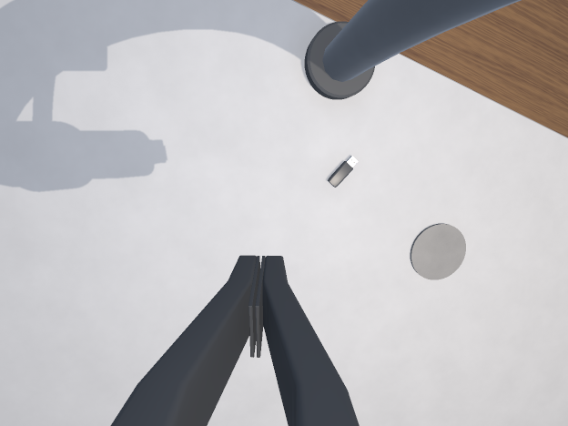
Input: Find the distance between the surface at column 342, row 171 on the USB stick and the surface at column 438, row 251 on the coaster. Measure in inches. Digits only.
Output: 8.1
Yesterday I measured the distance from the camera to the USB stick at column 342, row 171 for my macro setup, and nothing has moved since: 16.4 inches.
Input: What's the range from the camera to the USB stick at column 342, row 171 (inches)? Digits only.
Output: 16.4
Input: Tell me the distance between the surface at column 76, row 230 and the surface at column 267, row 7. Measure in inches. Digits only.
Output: 14.5
